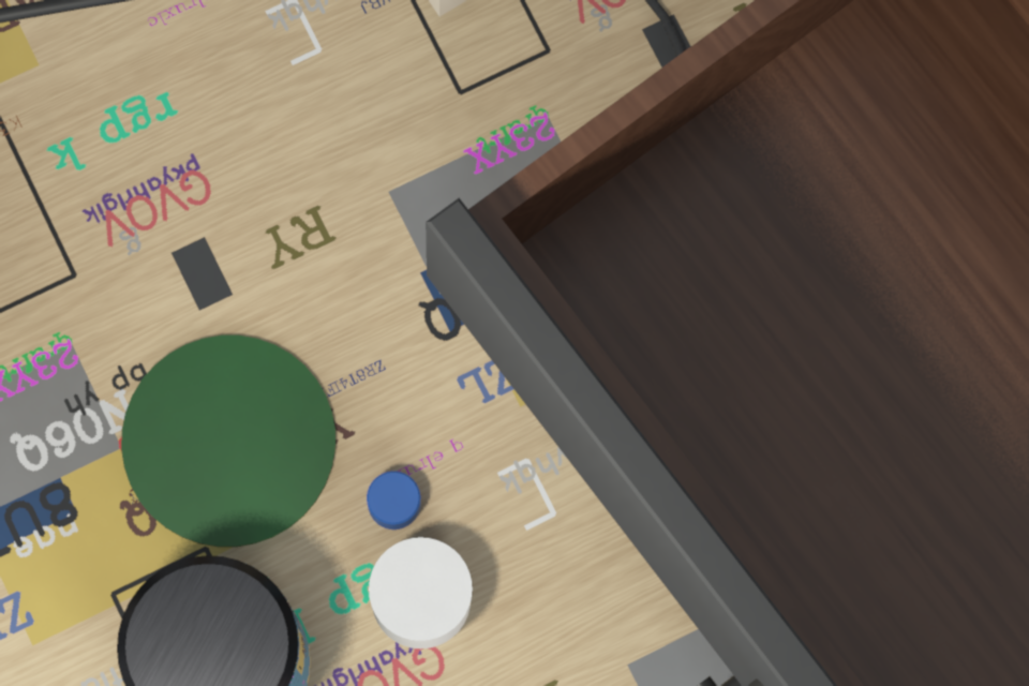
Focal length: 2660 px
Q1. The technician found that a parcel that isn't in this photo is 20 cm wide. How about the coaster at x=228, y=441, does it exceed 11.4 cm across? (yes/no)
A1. No.

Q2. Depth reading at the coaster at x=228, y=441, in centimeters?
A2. 120.4

